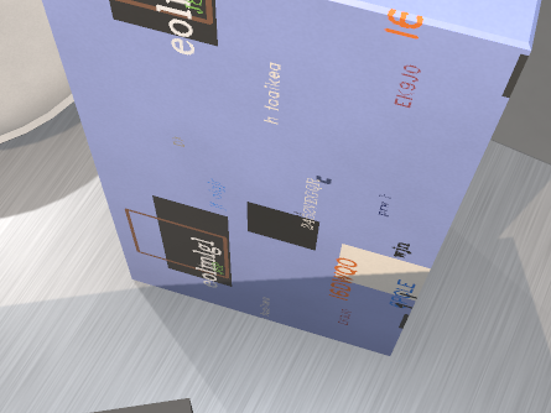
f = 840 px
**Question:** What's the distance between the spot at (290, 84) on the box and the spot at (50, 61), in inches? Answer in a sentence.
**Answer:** The straight-line distance between the spot at (290, 84) on the box and the spot at (50, 61) is 7.5in.

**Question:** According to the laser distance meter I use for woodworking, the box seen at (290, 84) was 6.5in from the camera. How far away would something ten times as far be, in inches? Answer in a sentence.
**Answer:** It works out to 65in.

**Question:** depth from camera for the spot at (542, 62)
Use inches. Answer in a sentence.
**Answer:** The camera sees the spot at (542, 62) at a depth of 49.7in.

